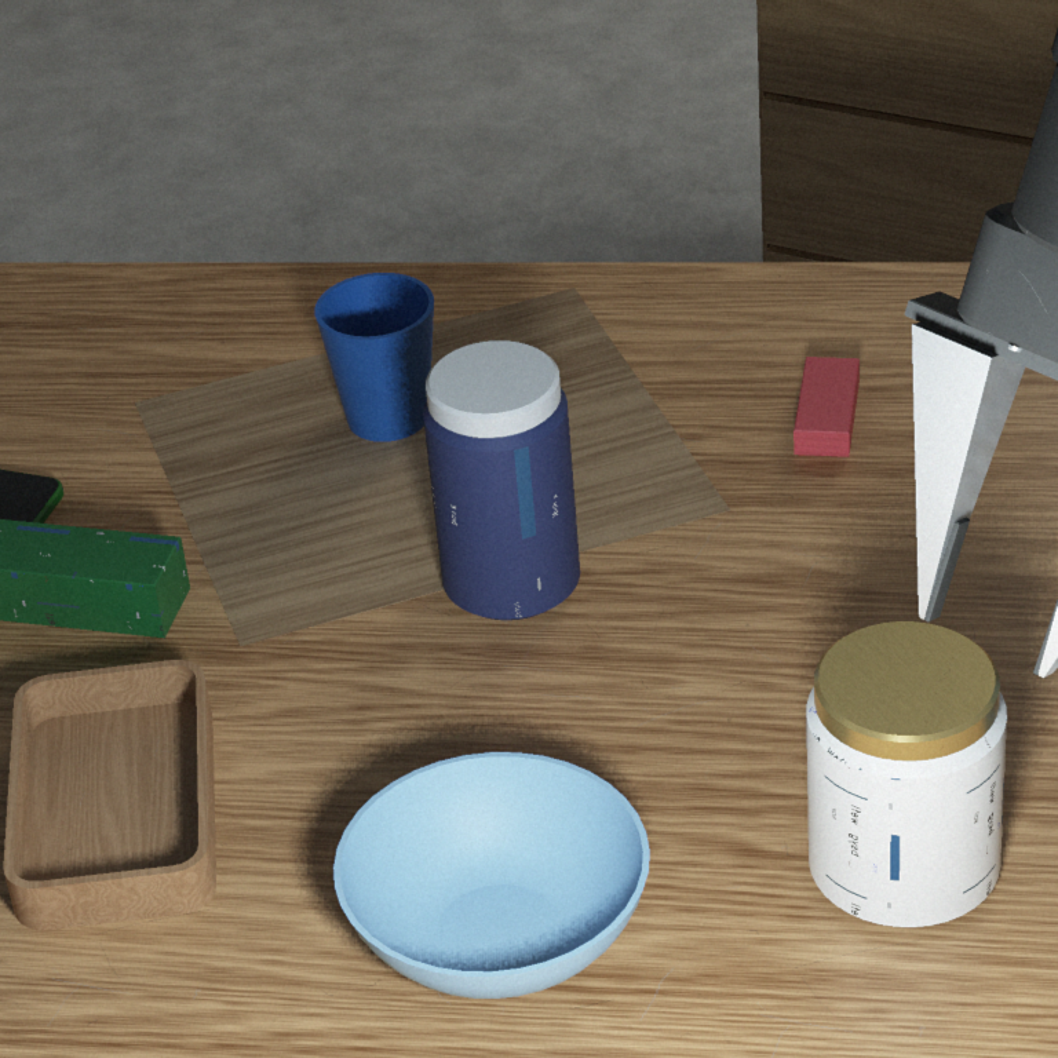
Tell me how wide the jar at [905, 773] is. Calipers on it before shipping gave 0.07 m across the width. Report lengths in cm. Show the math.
Real span = 7.0 cm, as given
So the width is 7.0 cm.
